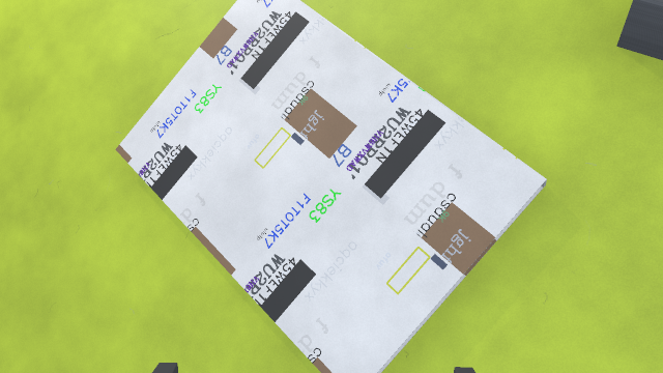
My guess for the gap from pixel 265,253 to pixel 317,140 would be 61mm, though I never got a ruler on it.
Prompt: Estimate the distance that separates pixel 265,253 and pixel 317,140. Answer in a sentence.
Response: Taking depth into account, pixel 265,253 and pixel 317,140 are 76mm apart.

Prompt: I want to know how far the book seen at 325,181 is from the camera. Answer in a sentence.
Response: Relative to the camera, the book seen at 325,181 sits at a depth of 331mm.

